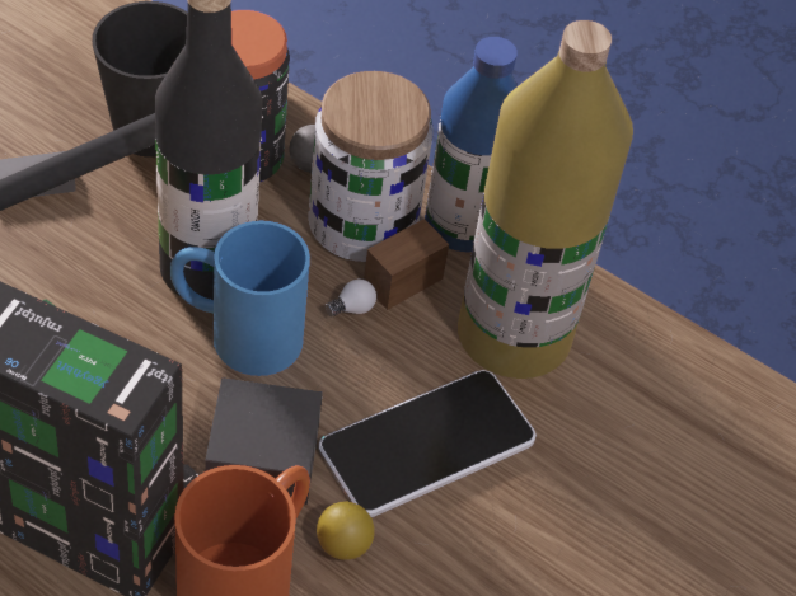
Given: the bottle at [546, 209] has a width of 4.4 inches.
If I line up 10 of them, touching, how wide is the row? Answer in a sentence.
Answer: That would be 44 inches.
